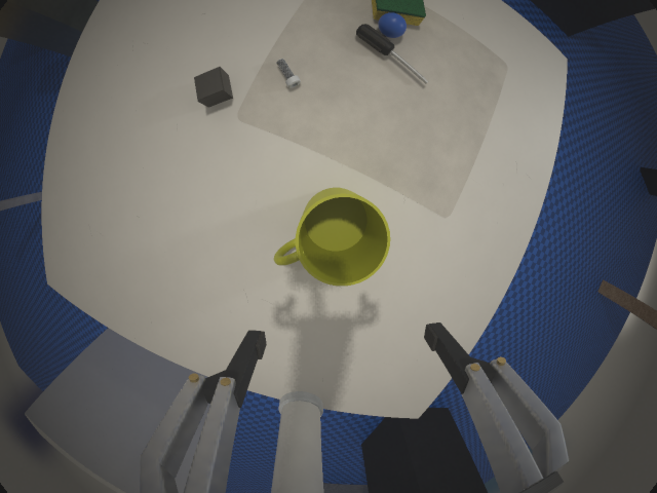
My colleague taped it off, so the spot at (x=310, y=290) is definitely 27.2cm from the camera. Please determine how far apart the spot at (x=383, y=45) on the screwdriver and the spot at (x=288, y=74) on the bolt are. approx. 9.7cm
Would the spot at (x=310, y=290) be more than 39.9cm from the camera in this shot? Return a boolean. false
